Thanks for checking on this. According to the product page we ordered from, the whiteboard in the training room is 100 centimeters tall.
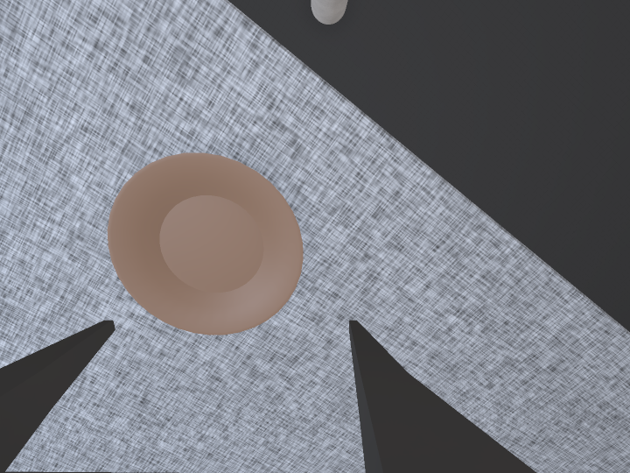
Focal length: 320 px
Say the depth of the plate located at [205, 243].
27.4 centimeters

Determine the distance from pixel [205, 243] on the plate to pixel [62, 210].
12.3 centimeters

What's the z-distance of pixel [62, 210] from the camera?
26.9 centimeters

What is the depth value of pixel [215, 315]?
28.7 centimeters

